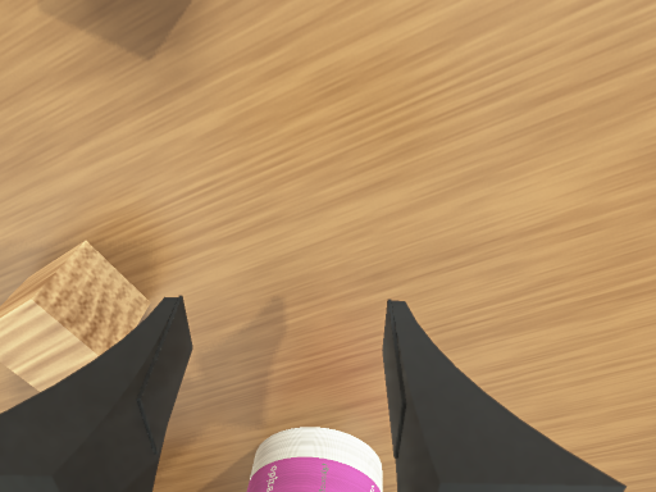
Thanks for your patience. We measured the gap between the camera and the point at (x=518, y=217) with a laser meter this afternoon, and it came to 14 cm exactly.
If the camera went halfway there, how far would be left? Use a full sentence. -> That comes to 7 cm.
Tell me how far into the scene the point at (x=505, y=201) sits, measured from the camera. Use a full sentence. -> The point at (x=505, y=201) is at a depth of 14 cm.
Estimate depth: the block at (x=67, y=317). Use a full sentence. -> The camera is separated from the block at (x=67, y=317) by 14 cm.
